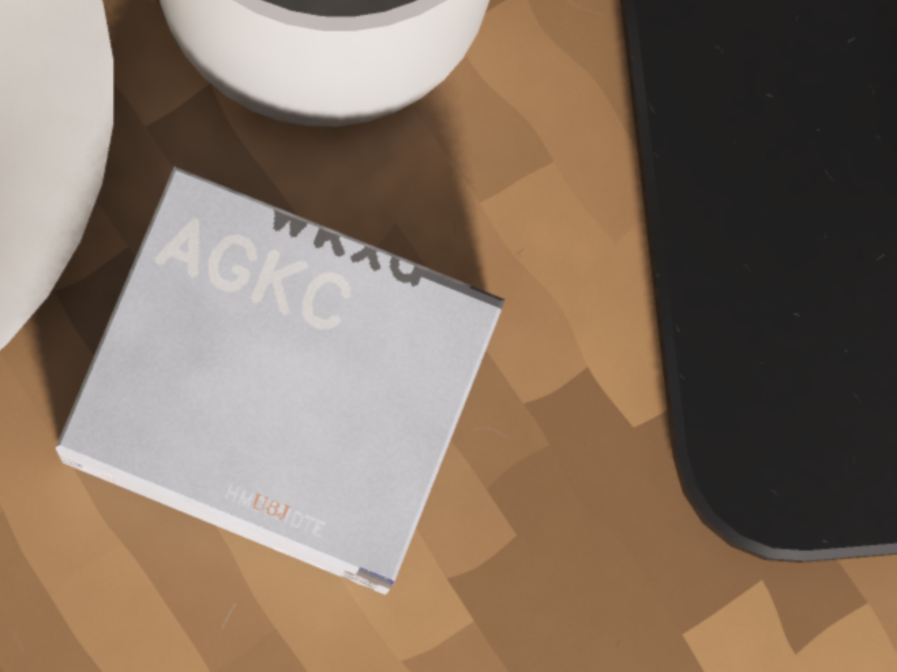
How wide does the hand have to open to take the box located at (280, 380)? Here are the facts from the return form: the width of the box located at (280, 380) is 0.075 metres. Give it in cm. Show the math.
True size = 7.5 cm (your figure)
So the width is 7.5 cm.
